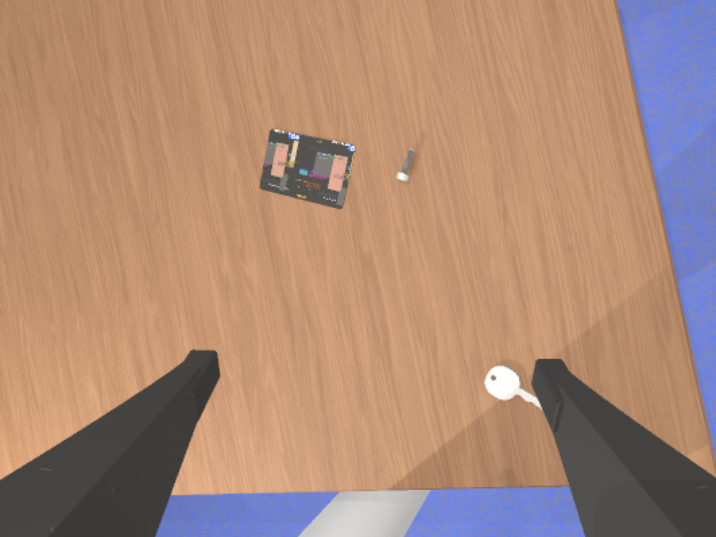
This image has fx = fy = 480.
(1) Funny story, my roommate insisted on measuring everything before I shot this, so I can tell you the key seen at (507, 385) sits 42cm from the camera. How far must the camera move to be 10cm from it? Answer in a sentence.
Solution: That comes to 32cm.
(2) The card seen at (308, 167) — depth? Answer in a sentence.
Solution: The range from the camera to the card seen at (308, 167) is 49.5cm.
